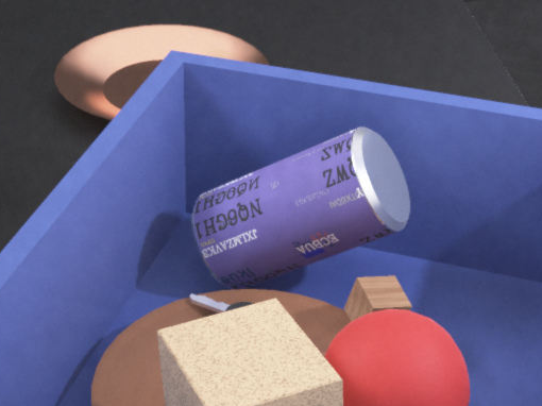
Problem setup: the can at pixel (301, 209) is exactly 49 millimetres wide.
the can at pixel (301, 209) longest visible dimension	101 millimetres.
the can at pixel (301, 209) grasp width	49 millimetres.
